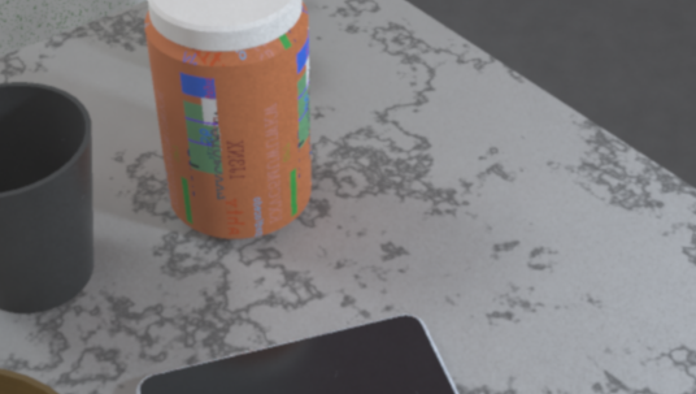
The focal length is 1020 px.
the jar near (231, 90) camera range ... 51 cm
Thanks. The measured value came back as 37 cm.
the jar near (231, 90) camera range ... 37 cm
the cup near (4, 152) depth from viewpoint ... 40 cm
